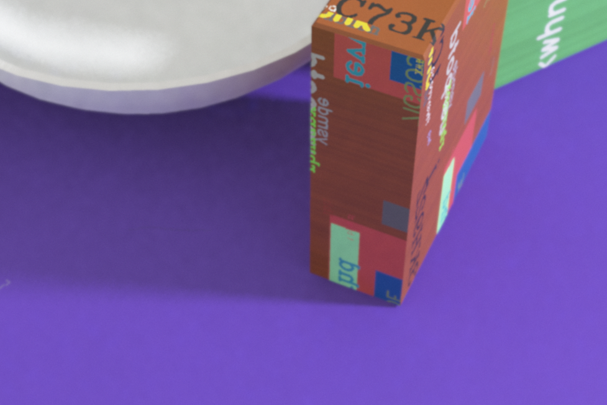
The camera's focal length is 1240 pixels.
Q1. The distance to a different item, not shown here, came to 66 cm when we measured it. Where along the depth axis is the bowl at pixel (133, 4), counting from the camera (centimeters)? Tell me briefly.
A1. Estimated at 42.8 cm.

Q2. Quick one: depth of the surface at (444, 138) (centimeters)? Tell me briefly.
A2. Depth: 32.9 cm.

